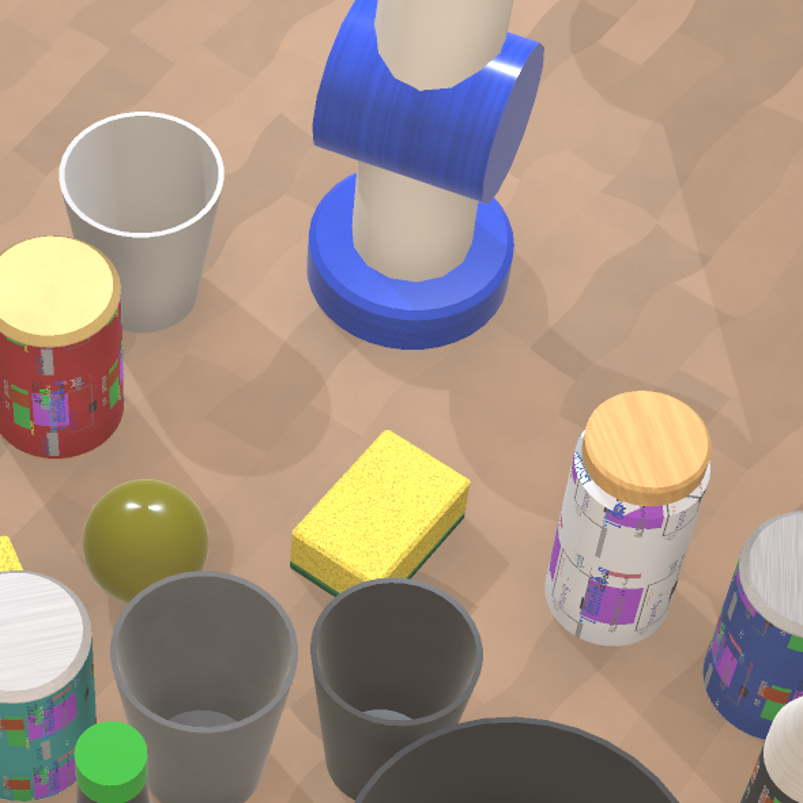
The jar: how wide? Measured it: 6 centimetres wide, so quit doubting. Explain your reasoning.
Real span = 6.0 cm (your figure)
There's nothing to calculate: the width is 6.0 cm.
